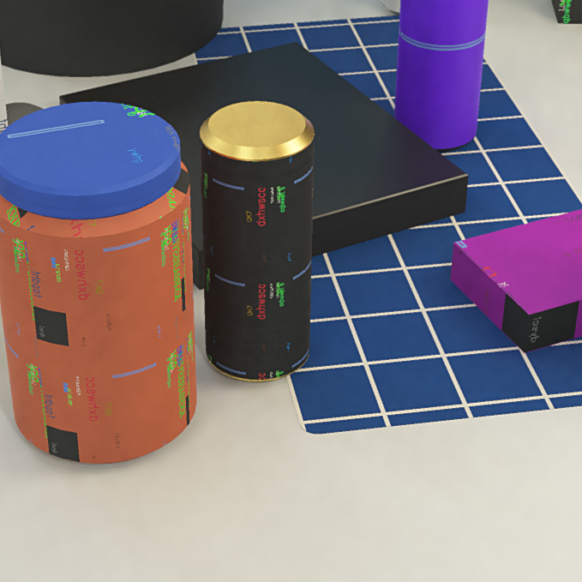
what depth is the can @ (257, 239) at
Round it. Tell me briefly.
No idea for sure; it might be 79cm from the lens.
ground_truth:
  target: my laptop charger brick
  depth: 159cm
About 67cm.

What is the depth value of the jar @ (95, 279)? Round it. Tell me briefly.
61cm or so.

